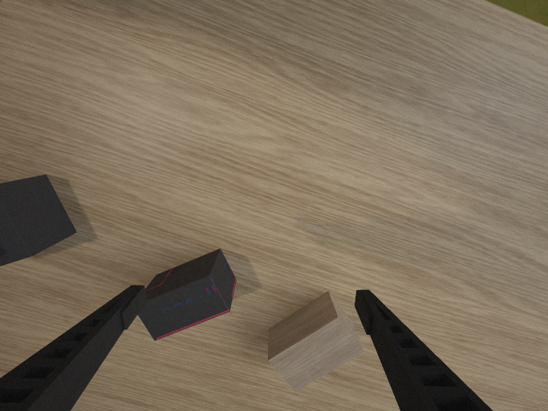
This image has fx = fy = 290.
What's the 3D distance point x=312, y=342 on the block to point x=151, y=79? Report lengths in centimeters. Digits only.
30.6
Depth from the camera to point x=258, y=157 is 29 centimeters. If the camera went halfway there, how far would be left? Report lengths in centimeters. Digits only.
14.5
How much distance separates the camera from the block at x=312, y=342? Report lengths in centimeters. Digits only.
29
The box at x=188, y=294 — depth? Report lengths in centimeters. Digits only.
26.1
